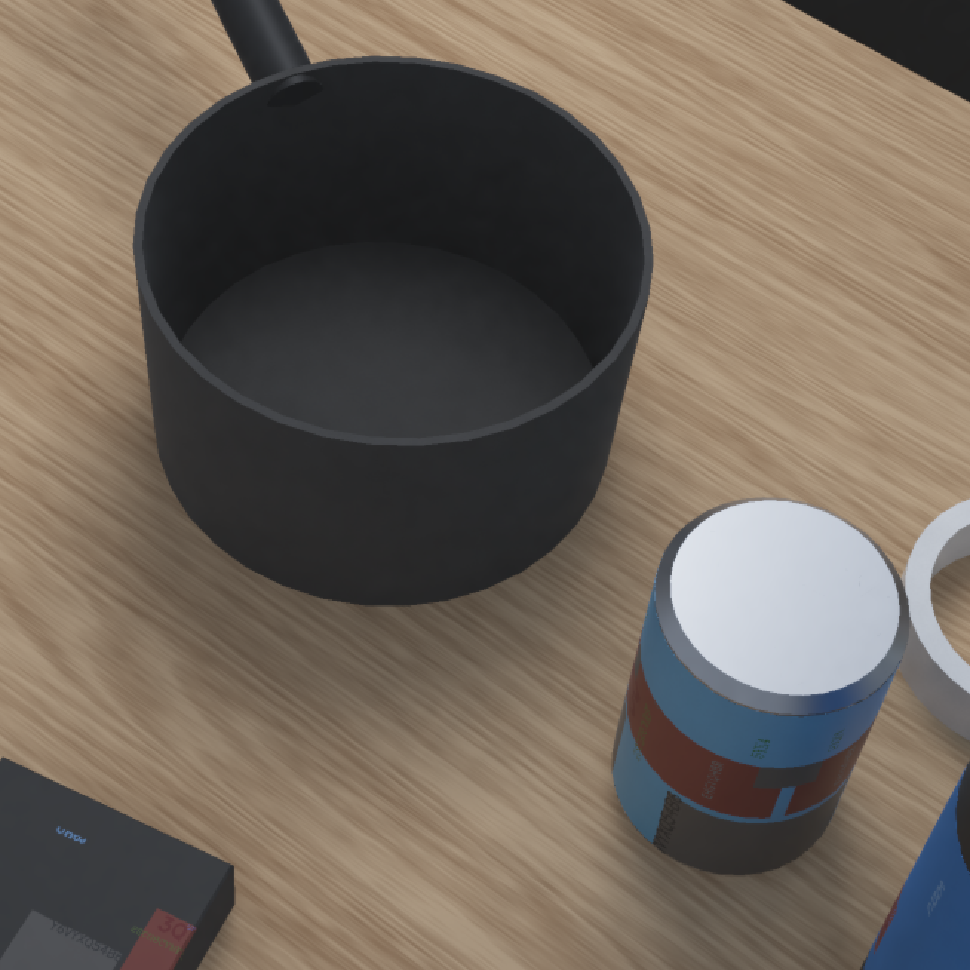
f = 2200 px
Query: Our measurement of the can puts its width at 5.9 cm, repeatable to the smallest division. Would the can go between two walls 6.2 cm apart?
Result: yep
